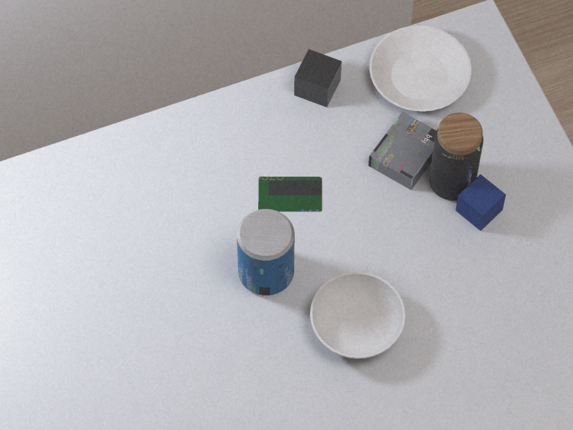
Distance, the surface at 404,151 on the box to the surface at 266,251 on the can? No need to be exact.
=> About 0.3 meters
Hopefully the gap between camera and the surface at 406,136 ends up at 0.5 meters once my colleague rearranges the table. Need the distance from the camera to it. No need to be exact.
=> About 2.6 meters
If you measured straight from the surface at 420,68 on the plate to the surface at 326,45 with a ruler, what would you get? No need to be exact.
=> About 0.5 meters
